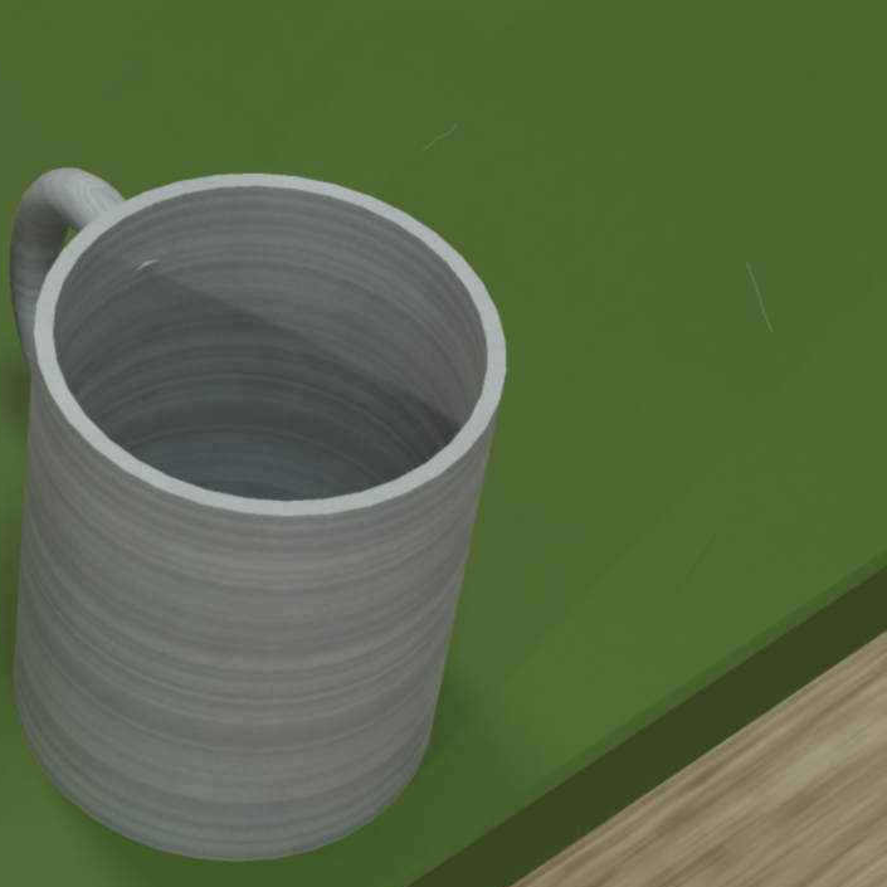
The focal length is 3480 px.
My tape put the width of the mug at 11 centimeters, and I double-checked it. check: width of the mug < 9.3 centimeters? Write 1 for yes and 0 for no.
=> 0
